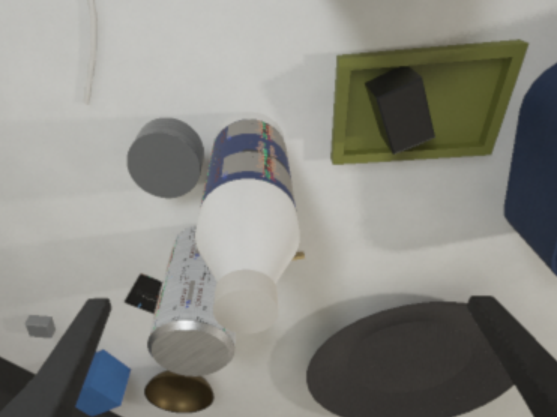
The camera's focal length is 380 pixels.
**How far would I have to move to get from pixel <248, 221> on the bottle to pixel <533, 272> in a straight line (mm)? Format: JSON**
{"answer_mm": 354}

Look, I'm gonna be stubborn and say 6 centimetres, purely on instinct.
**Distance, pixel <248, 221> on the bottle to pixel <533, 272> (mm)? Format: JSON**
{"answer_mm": 354}

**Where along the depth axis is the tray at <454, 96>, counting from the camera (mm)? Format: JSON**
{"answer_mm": 304}

